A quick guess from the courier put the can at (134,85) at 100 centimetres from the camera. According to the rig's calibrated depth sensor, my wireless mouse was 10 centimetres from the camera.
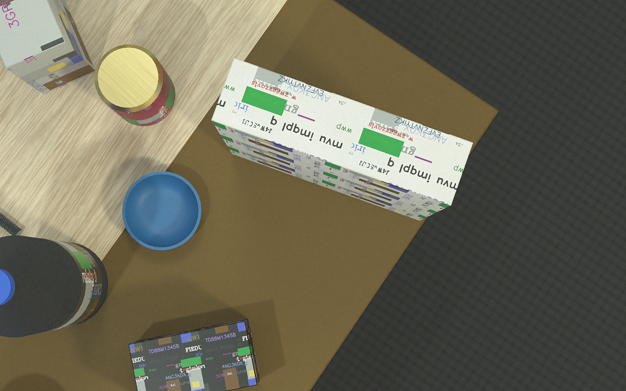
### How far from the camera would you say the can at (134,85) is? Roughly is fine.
121 centimetres

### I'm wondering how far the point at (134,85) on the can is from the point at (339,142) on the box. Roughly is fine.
27 centimetres

